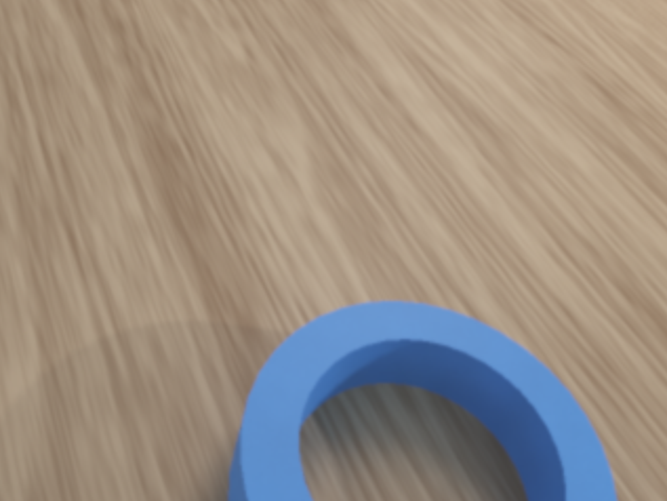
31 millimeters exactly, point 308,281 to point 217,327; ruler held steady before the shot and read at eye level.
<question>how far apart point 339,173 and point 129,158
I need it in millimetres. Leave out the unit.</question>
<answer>67</answer>
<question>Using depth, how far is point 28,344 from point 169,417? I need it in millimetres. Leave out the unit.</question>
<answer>38</answer>
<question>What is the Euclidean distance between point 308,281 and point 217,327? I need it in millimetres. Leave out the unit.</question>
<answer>31</answer>
